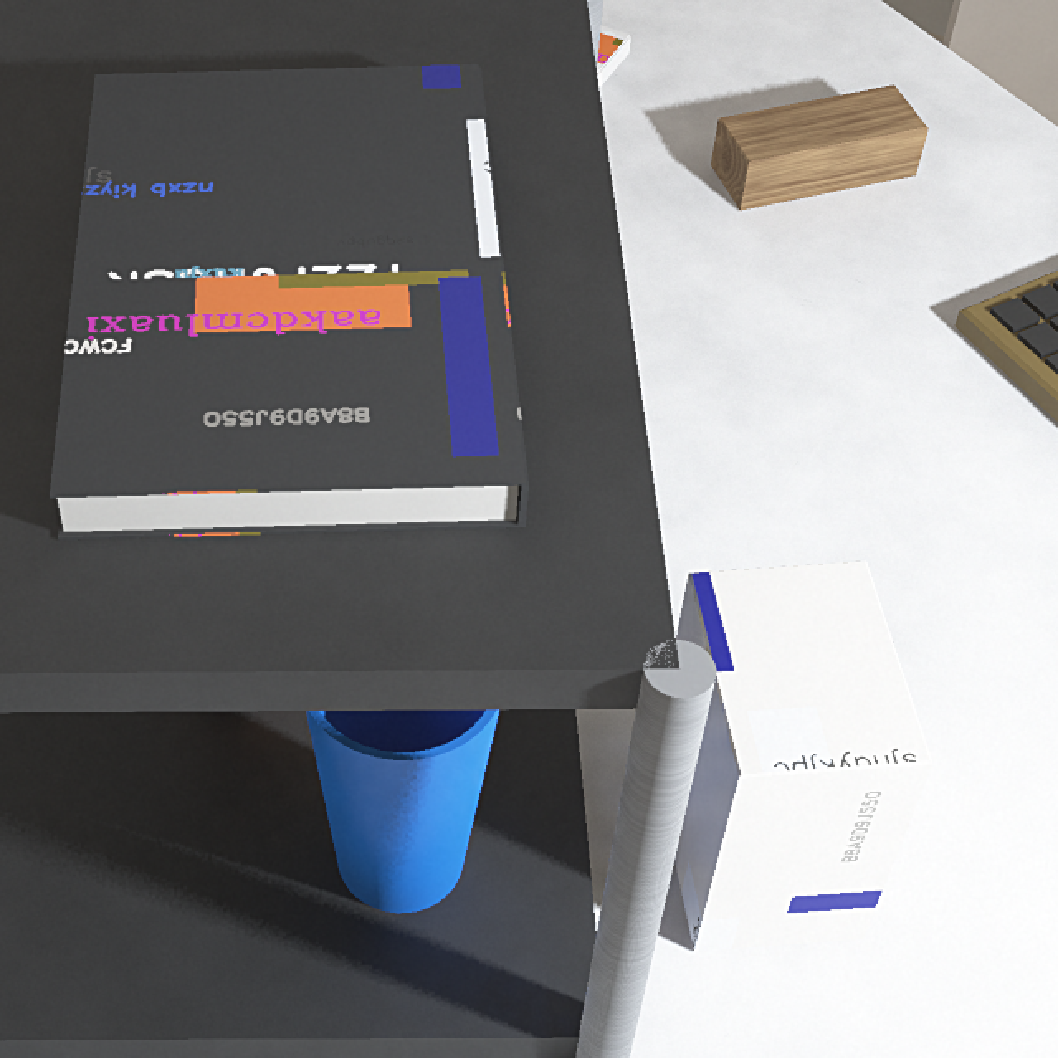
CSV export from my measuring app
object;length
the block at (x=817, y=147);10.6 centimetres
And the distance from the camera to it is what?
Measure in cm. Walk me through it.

Actual span: about 10.6 cm (as stated)
Opposite edges: (713, 167), (924, 125)
Span in pixels = sqrt((924 - 713)^2 + (167 - 125)^2) = 215 px
Focal length: about 1880 px
Depth = focal length * actual span / span in pixels = 1880 * 10.6 / 215 = 92.7 cm
